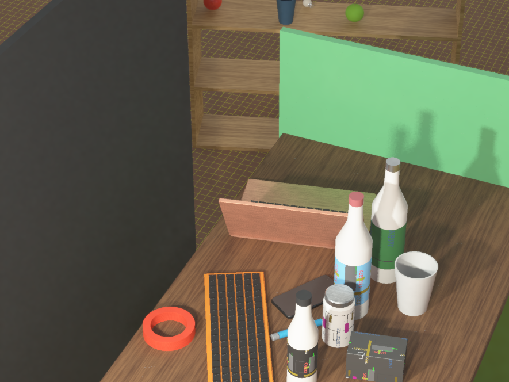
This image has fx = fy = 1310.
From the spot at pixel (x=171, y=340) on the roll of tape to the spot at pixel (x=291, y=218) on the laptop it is 0.38m.
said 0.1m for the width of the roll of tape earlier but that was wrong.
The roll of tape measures 0.11m across.
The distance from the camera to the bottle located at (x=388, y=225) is 2.76m.
